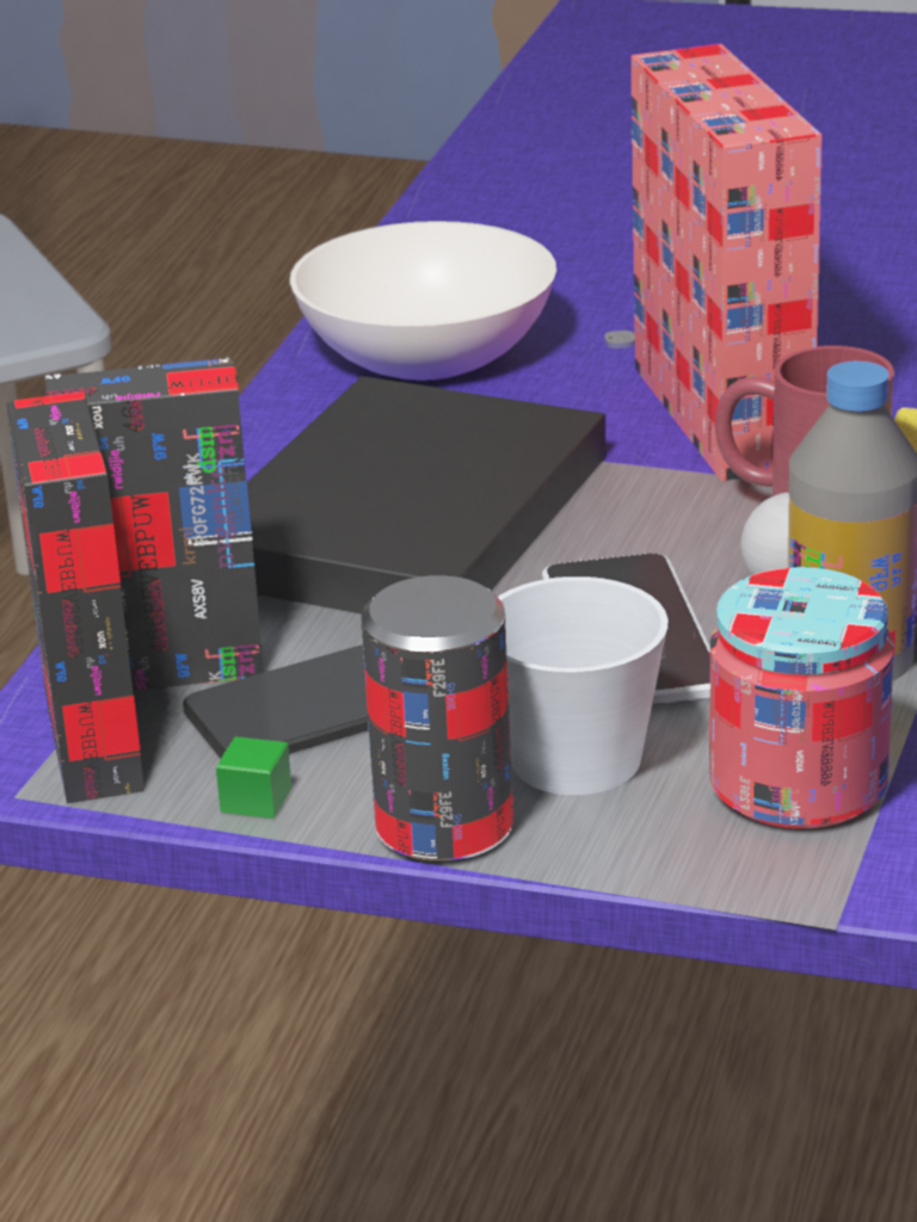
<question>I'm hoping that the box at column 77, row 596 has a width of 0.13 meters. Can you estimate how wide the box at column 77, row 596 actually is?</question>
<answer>0.04 meters</answer>
